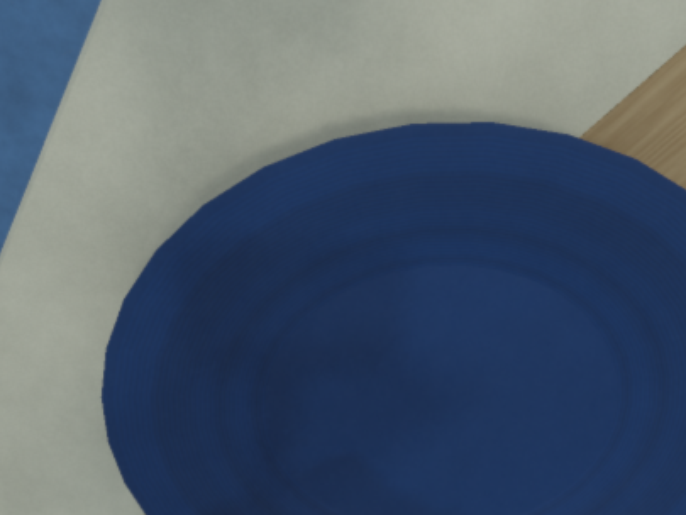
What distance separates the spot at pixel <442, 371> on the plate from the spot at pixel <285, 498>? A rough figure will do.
Approx. 0.09 m.

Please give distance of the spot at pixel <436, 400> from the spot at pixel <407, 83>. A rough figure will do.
Approx. 0.11 m.

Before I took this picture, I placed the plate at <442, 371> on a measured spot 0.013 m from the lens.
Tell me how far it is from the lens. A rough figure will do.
Roughly 0.19 m. The 0.013 m figure must have the wrong number or unit.

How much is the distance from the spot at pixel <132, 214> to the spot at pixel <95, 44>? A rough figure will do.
Approx. 0.05 m.

